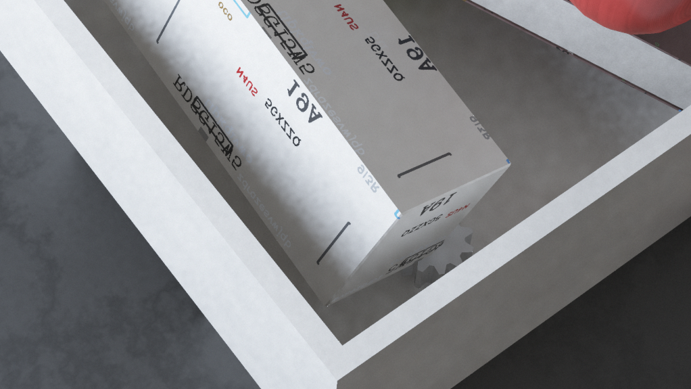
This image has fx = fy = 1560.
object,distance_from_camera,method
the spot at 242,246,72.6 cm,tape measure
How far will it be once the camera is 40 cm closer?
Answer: 32.6 cm
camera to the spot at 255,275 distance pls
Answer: 71.9 cm
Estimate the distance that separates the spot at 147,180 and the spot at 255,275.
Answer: 10.7 cm
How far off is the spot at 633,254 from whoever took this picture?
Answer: 88.1 cm
